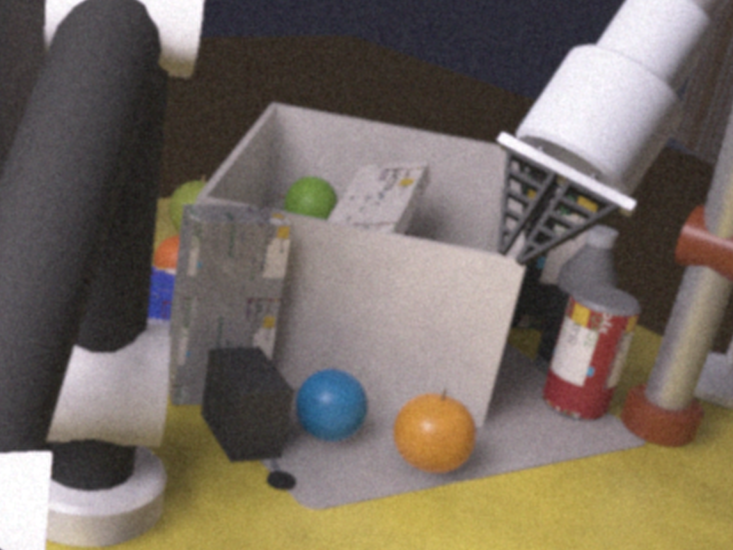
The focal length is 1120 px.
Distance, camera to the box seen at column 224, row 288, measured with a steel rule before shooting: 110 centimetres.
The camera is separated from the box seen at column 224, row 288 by 110 centimetres.
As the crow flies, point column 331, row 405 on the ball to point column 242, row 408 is 9.6 centimetres.
